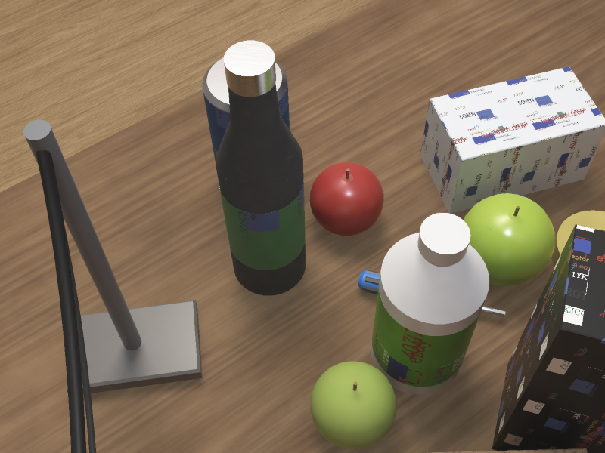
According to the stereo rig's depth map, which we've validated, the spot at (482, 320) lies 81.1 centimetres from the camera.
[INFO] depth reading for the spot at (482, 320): 81.1 centimetres
